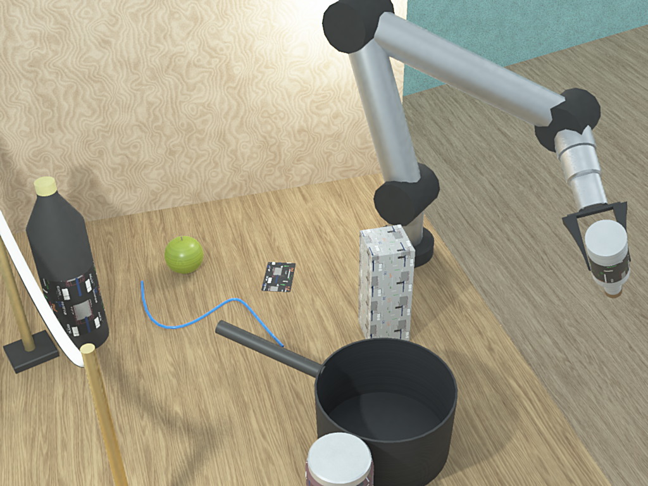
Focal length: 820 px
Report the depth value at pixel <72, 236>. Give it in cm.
125.1 centimeters.
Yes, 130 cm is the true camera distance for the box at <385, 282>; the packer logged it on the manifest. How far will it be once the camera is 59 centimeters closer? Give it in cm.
71 centimeters.
